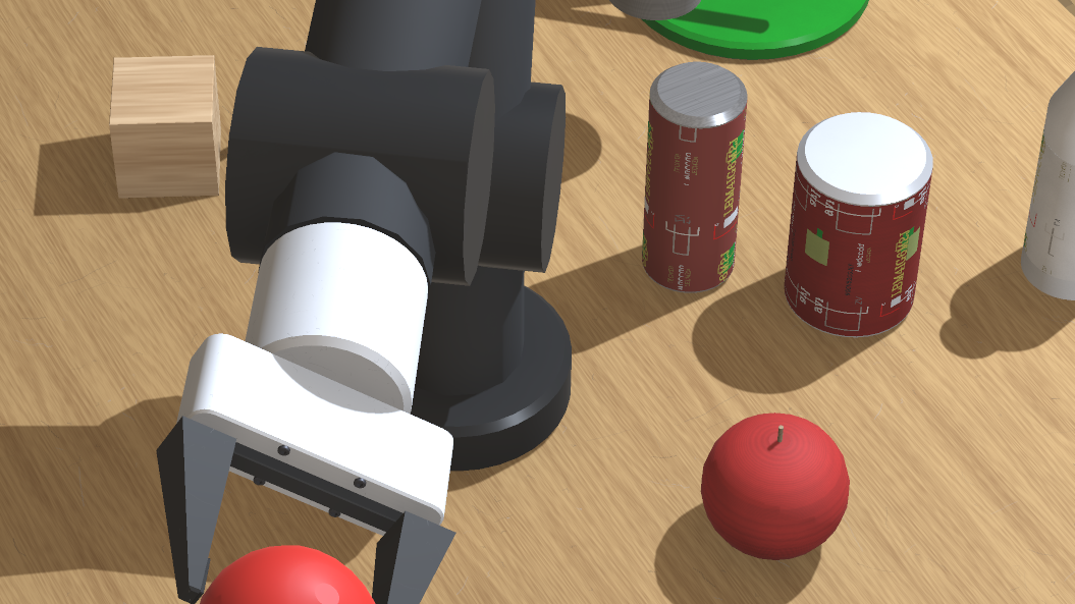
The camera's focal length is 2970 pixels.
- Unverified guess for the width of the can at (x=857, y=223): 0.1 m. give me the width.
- The can at (x=857, y=223): about 0.07 m.
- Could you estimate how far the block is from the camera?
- 1.69 m from the camera.
